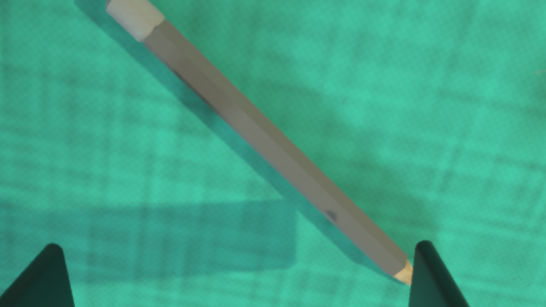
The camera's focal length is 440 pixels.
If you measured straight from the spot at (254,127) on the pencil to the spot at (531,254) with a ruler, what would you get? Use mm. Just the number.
92
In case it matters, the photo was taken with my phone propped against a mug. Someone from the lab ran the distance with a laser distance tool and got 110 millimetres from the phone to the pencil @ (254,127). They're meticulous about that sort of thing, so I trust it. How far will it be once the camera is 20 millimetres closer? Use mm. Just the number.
90
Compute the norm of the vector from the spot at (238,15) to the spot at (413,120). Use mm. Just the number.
53
